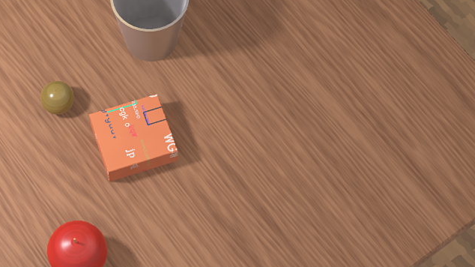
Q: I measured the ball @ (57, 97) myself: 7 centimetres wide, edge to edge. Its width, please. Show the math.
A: True size = 7.0 cm, as given
No estimate is needed, so the answer is 7.0 cm.
